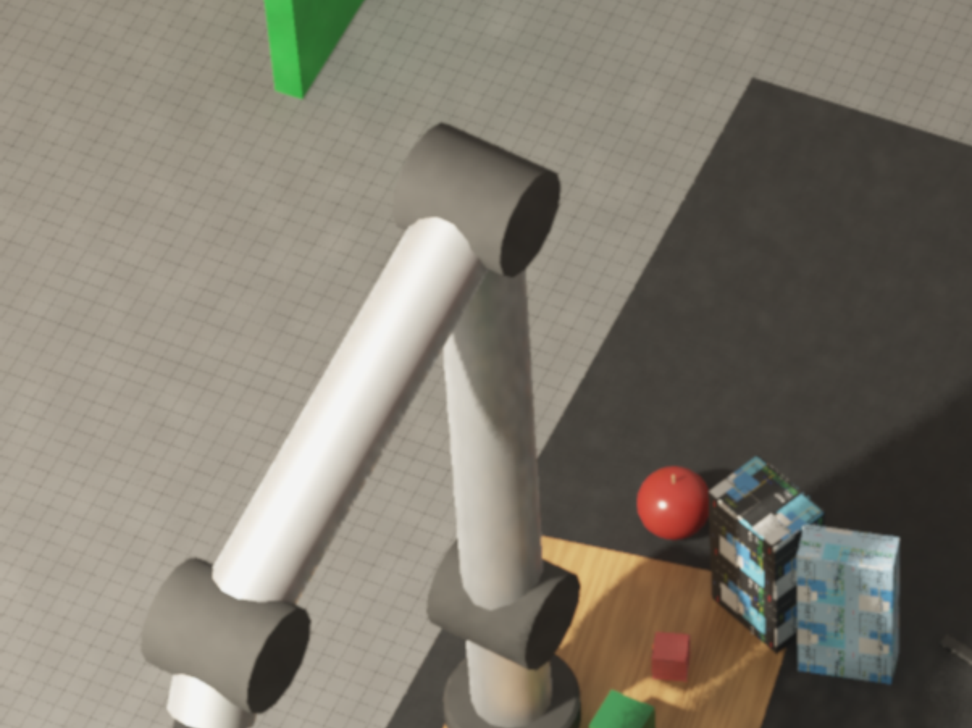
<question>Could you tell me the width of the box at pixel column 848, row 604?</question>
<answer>About 0.09 m.</answer>
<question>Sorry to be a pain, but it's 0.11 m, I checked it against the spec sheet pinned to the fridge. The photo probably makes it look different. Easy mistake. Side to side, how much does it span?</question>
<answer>0.11 m.</answer>
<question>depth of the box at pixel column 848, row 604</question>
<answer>About 6.29 m.</answer>
